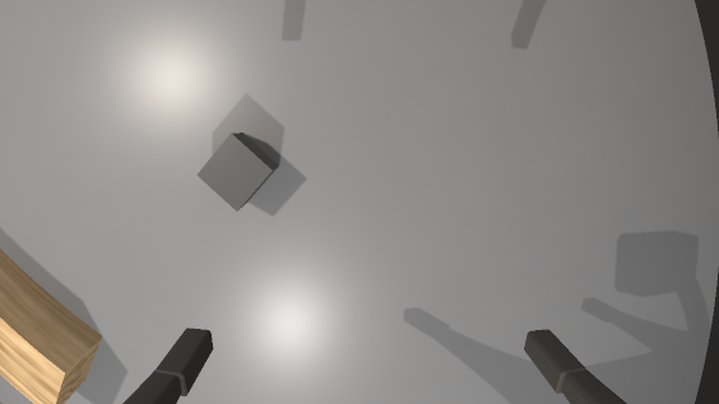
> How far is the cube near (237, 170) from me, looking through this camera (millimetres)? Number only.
233
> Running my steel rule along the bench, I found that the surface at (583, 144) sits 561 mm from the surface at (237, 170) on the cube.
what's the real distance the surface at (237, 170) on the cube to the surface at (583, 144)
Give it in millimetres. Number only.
561
